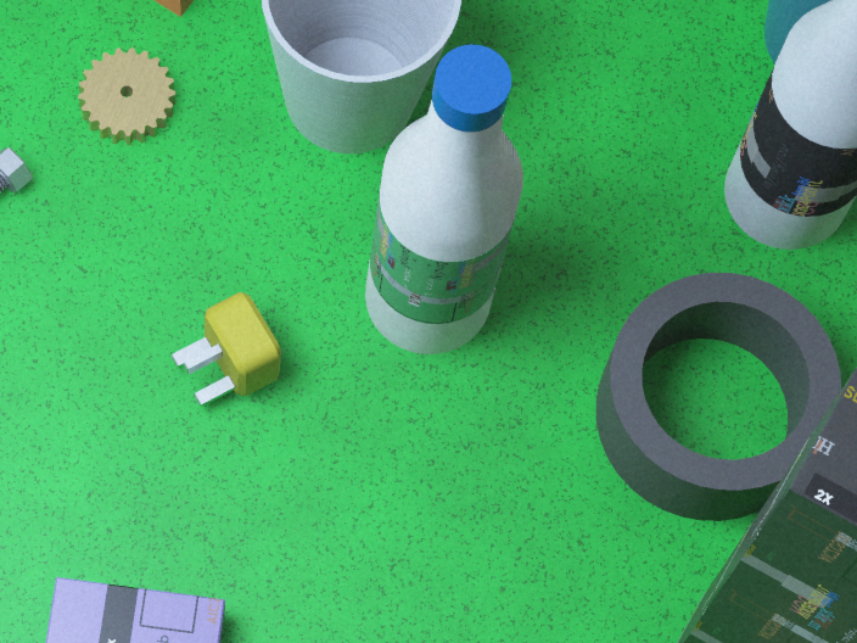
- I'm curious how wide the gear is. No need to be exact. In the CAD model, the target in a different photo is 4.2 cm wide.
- ~5 cm
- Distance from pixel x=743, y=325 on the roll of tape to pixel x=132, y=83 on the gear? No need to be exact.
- ~31 cm
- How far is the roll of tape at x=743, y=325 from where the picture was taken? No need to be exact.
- ~124 cm
